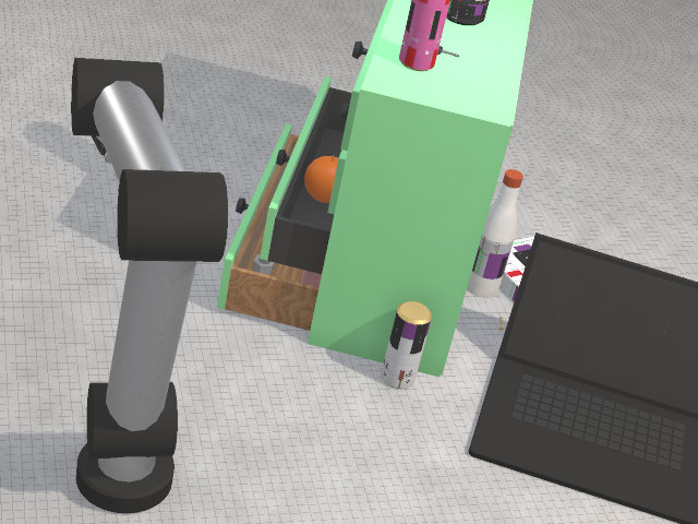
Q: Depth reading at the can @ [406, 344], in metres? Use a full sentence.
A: The camera sees the can @ [406, 344] at a depth of 2.04 meters.
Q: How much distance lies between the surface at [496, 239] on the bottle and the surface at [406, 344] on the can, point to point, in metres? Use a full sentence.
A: In the real scene, the surface at [496, 239] on the bottle and the surface at [406, 344] on the can are separated by 0.31 meters, point to point.
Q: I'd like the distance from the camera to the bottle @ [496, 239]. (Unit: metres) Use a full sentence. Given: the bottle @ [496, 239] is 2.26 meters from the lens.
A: In camera coordinates, the bottle @ [496, 239] has a depth of 2.26 meters.
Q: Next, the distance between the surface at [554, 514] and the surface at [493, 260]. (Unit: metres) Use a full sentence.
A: Measured point to point, the surface at [554, 514] and the surface at [493, 260] are 0.5 meters apart.
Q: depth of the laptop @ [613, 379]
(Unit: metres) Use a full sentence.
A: The distance between the lens and the laptop @ [613, 379] is 2.15 meters.
